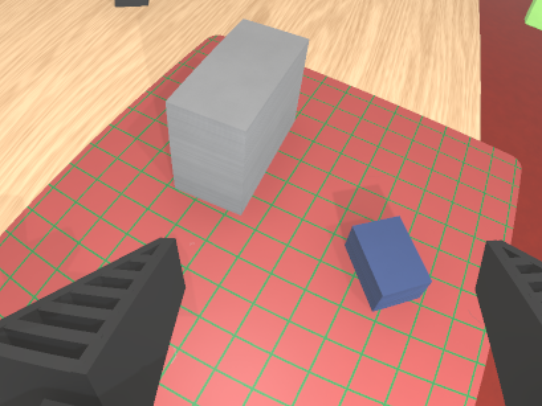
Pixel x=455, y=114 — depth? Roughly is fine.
Roughly 17 in.
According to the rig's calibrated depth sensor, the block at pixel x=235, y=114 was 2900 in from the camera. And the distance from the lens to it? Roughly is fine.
I think there's been a mix-up: it looks like 11 in, not 2900 in.
